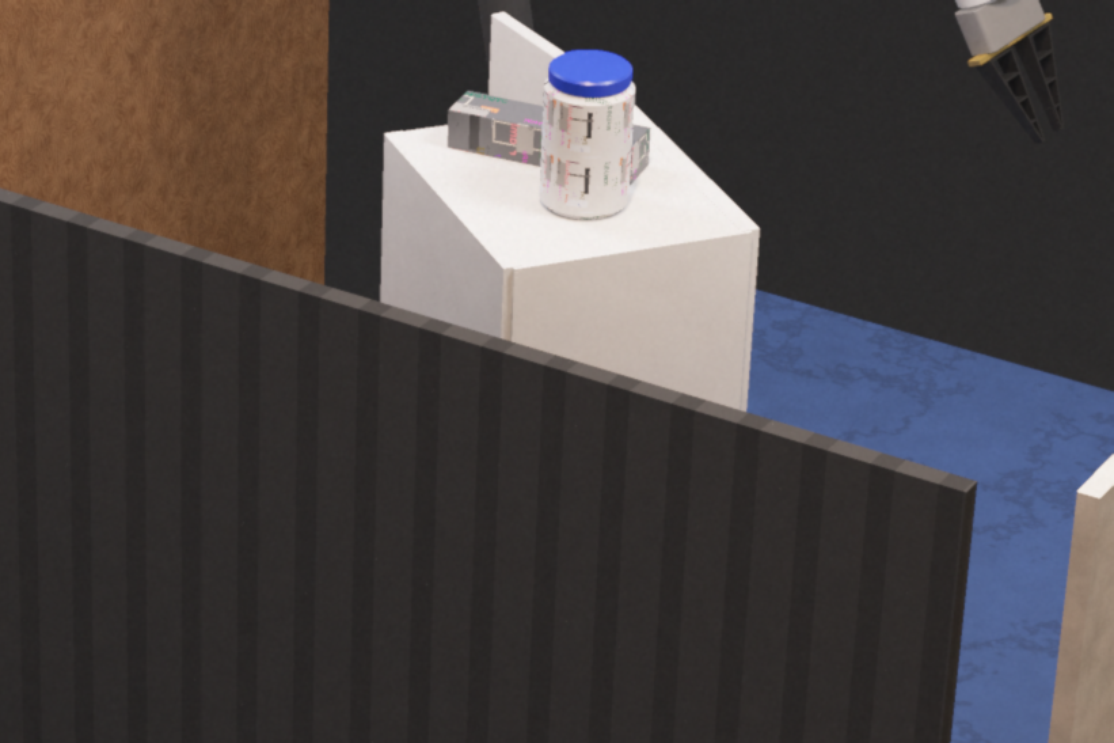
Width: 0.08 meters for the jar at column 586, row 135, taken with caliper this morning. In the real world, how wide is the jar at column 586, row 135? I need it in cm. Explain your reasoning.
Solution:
Real size: about 8.0 cm (from the question)
No estimate is needed, so the answer is 8.0 cm.
